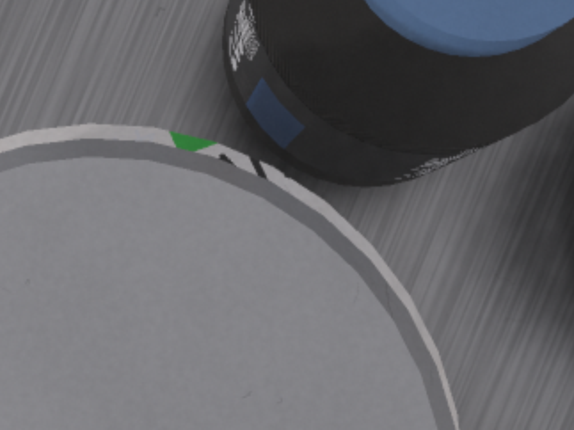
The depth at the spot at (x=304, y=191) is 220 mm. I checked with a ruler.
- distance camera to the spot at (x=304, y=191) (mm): 220
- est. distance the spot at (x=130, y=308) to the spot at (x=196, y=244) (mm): 9
